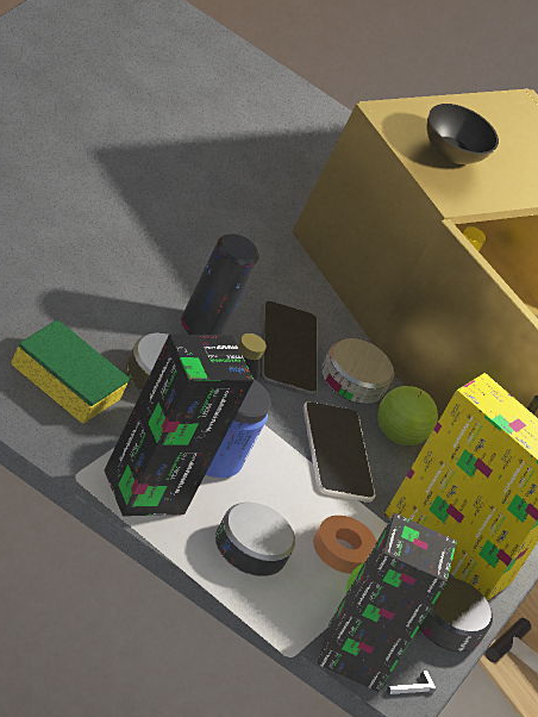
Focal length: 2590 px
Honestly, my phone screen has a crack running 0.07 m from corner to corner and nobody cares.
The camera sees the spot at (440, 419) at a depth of 2.91 m.
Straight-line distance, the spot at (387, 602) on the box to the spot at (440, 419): 0.28 m.
